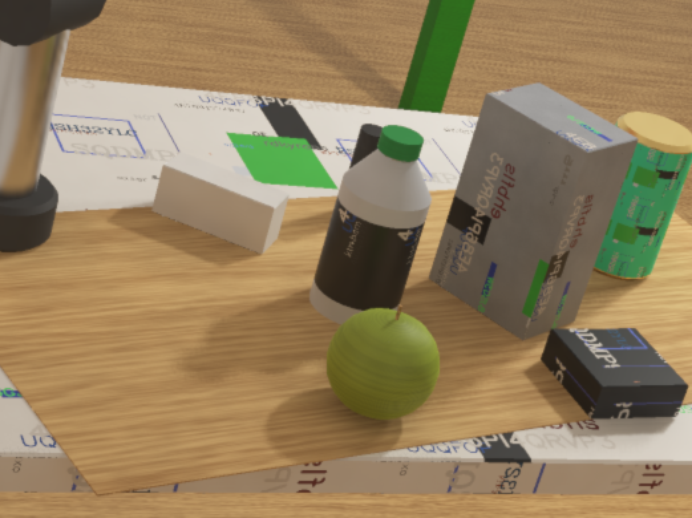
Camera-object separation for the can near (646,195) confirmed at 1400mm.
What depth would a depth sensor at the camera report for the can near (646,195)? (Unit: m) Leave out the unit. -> 1.4
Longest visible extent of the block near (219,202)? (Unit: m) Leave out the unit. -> 0.08
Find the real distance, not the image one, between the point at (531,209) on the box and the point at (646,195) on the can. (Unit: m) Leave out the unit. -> 0.14
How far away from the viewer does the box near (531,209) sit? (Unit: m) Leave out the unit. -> 1.29
